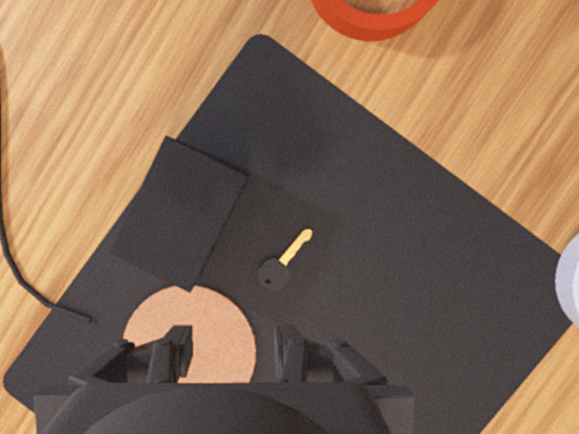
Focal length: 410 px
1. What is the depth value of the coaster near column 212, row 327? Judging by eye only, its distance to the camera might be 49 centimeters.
30.7 centimeters
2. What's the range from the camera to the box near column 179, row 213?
26 centimeters
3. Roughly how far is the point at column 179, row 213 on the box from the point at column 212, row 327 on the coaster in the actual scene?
9.8 centimeters
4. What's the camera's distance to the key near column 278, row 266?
30.6 centimeters
